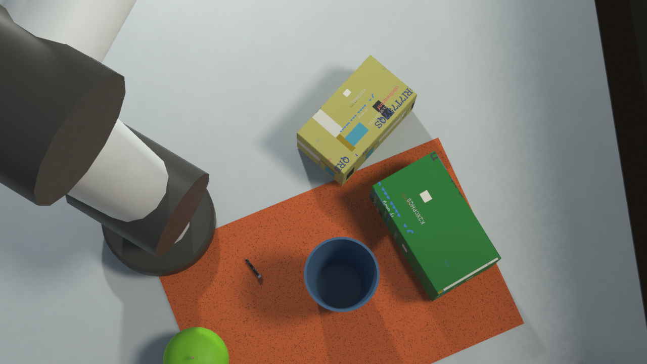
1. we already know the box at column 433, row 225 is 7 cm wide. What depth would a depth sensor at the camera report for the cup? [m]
0.97 m
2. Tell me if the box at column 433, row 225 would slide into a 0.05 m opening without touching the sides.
no
